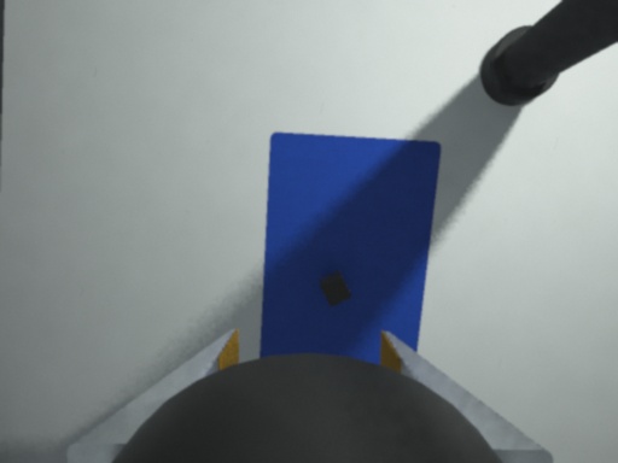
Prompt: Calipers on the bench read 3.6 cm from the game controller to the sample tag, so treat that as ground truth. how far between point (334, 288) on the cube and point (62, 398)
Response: 48.8 cm.

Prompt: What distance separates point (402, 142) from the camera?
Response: 32.5 cm.

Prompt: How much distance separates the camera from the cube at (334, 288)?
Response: 31.5 cm.

